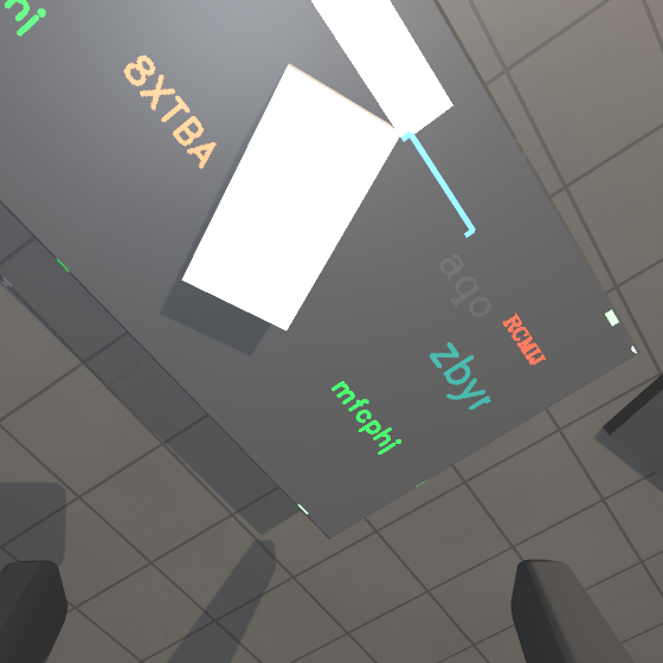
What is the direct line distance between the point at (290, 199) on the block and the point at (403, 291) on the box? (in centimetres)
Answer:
3.6
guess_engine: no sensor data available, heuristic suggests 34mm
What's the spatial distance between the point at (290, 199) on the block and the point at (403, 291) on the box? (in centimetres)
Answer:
3.6
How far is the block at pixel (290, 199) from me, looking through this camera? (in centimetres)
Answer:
10.4
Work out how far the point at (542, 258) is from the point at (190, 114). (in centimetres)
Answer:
7.4
